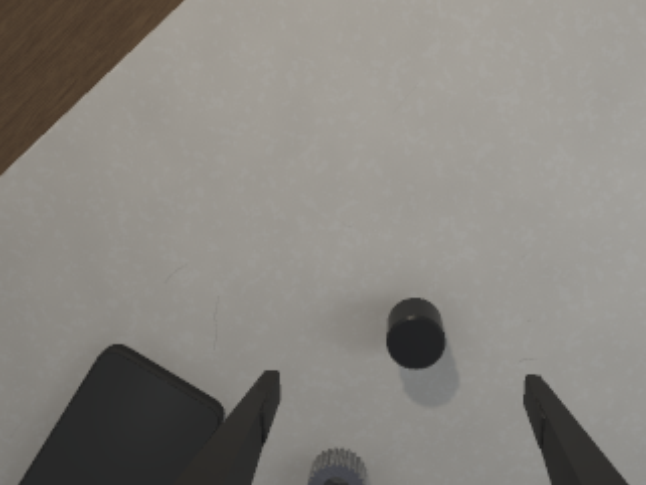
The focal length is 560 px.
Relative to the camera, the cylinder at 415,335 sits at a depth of 28cm.
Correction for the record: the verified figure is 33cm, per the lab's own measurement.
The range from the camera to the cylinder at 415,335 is 33cm.
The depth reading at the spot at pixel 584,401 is 36cm.
